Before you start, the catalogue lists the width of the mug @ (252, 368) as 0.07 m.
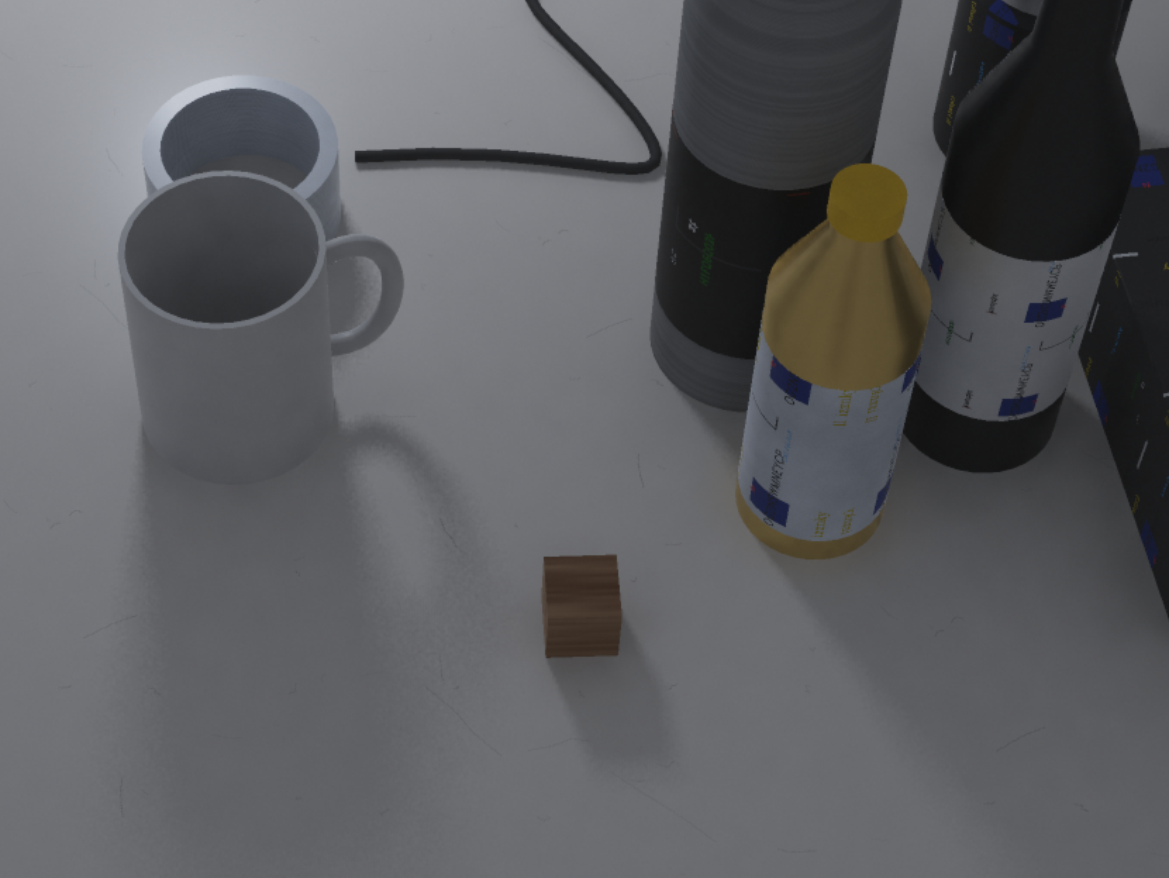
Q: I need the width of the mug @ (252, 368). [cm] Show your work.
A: Actual size ~ 7.0 cm (from the question)
No estimate is needed, so the answer is 7.0 cm.
